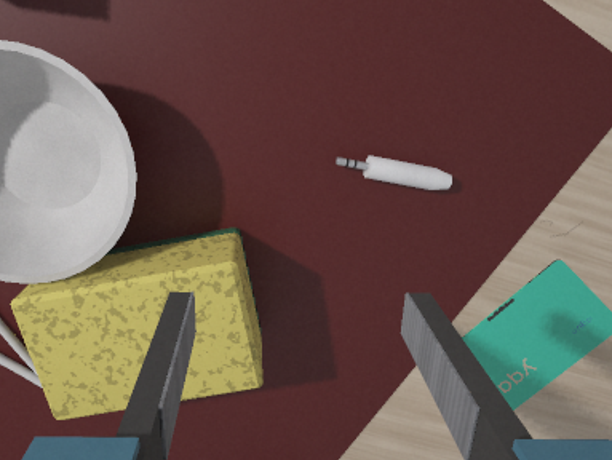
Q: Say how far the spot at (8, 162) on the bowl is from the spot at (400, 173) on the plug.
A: 16.6 cm or so.
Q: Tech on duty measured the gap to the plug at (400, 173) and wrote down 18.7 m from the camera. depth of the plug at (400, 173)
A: I think there's been a mix-up: it looks like 18.7 cm, not 18.7 m.
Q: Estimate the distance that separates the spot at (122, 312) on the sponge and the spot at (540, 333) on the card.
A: ~20.1 cm
